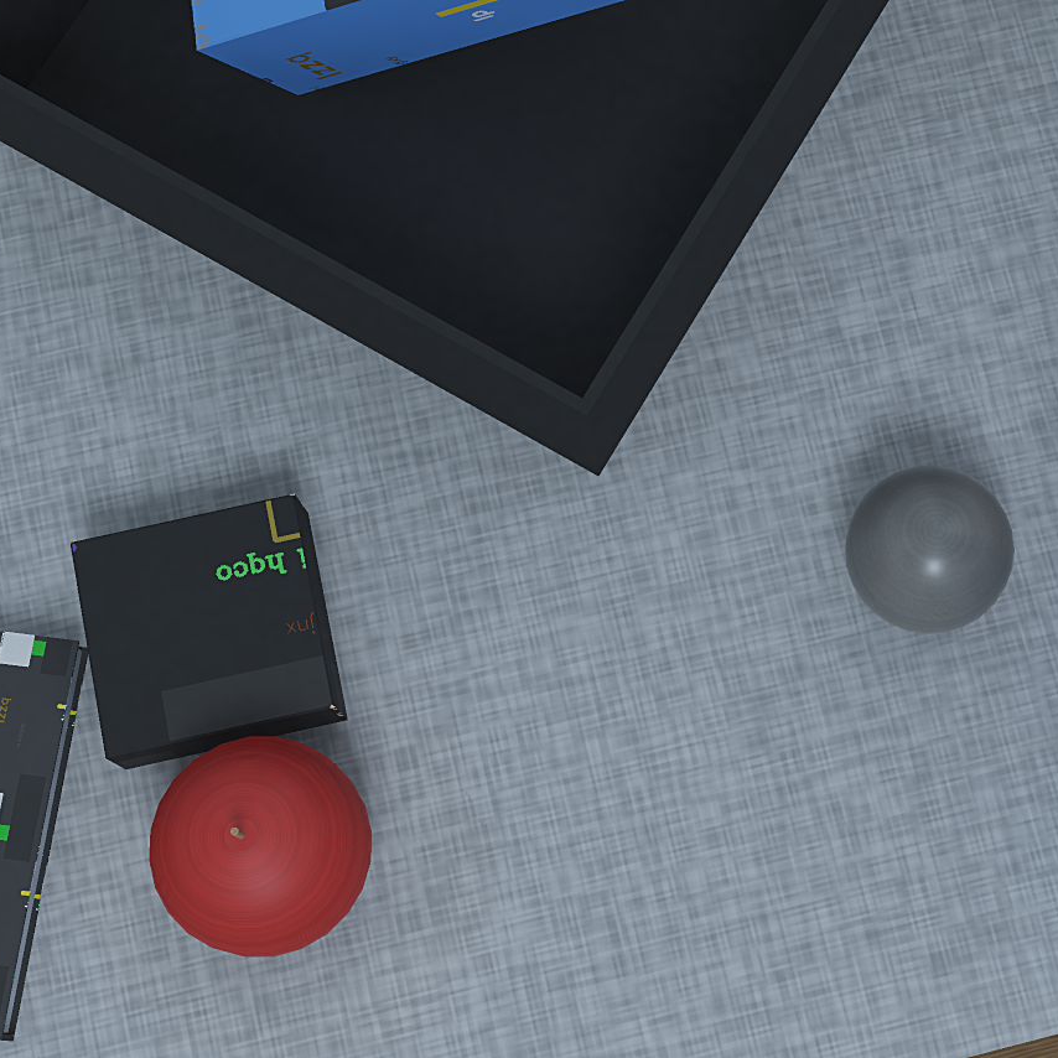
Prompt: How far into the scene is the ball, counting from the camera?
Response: The ball is at a depth of 29.4 in.

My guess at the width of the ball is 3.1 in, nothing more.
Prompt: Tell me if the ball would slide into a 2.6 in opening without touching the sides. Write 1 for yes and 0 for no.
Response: 1

